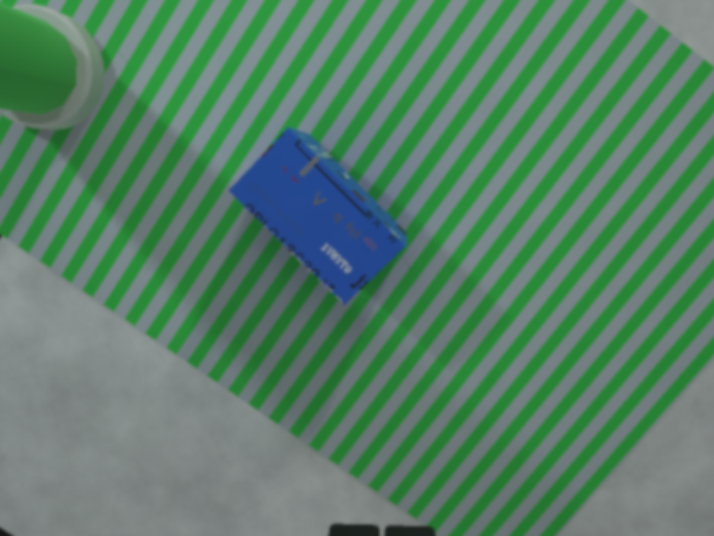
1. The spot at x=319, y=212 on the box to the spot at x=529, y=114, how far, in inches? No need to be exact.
approximately 7 inches
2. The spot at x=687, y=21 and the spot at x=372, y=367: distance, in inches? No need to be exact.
approximately 14 inches
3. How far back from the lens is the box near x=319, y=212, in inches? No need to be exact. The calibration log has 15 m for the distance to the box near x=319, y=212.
About 15 inches, going by the photo. Is 15 m a typo?
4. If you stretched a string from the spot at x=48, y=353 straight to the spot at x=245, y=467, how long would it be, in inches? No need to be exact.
approximately 8 inches
